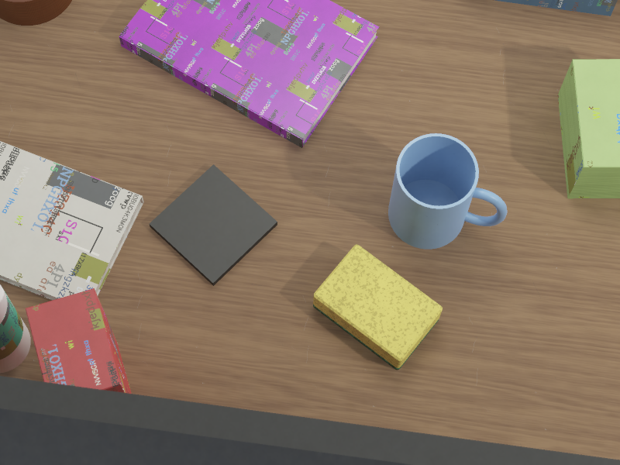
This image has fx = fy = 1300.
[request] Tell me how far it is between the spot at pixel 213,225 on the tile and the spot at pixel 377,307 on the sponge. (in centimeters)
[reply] about 18.9 centimeters
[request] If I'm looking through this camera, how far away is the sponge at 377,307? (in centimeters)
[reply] about 125.8 centimeters
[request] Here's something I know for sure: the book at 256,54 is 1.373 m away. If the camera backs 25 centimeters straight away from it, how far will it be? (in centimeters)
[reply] 162.3 centimeters
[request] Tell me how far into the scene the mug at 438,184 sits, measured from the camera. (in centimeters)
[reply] about 134.1 centimeters
